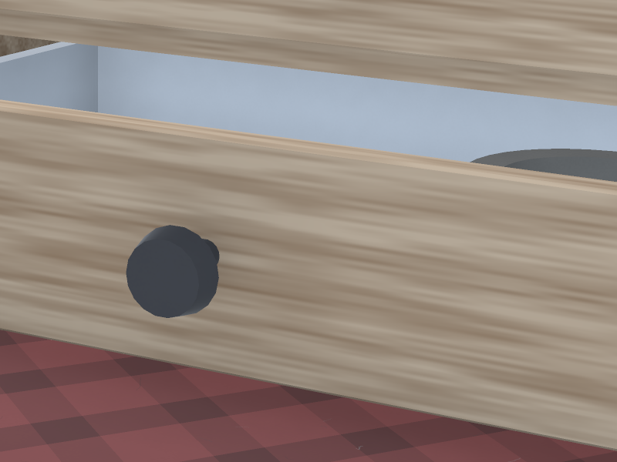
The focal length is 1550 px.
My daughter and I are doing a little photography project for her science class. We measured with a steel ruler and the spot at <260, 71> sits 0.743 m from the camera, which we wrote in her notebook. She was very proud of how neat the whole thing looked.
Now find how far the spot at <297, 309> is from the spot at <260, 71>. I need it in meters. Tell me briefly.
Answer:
Straight-line distance, the spot at <260, 71> to the spot at <297, 309>: 0.259 m.
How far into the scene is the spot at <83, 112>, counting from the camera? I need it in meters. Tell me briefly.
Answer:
The distance from the camera to the spot at <83, 112> is 0.53 m.
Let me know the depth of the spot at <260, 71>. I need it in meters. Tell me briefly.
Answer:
The z-distance from the camera to the spot at <260, 71> is 0.743 m.
